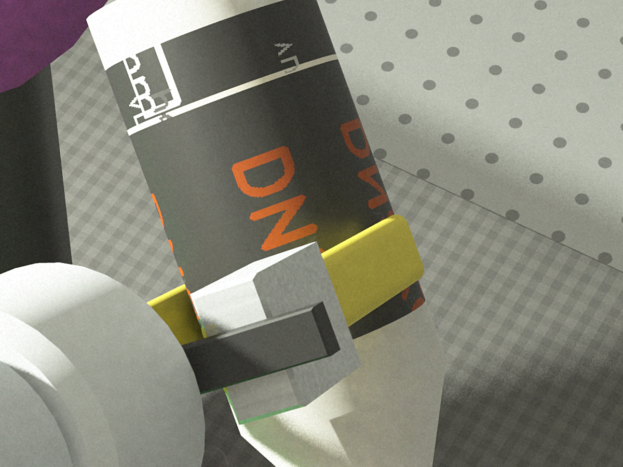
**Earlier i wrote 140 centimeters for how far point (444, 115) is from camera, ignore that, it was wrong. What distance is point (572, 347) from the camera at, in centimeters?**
88.9

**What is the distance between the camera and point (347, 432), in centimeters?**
45.1

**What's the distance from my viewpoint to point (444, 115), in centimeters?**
179.7

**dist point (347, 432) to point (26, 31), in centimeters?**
16.1

